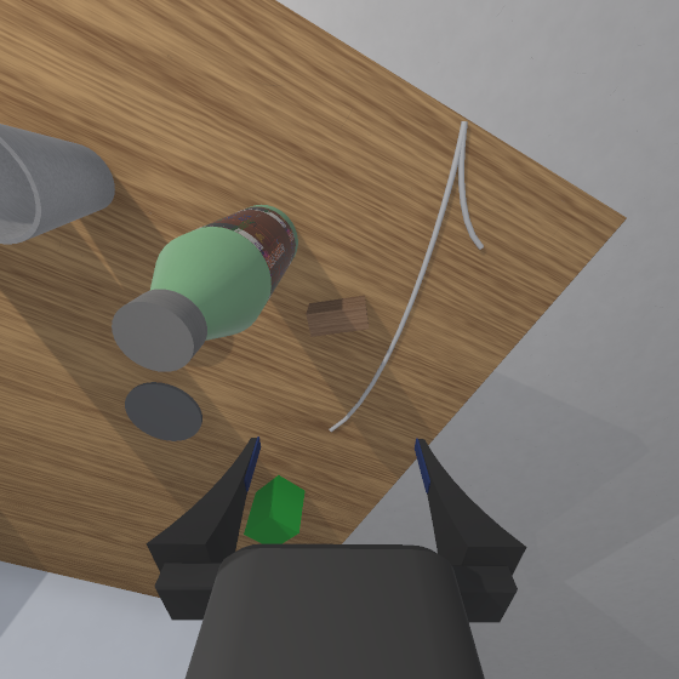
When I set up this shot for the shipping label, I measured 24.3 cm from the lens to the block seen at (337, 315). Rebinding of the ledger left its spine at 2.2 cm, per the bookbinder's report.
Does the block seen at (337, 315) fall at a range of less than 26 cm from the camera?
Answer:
yes
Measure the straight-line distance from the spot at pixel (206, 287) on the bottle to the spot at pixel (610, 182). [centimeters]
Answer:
108.2 cm
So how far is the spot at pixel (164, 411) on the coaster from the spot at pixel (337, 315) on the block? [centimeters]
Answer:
21.7 cm
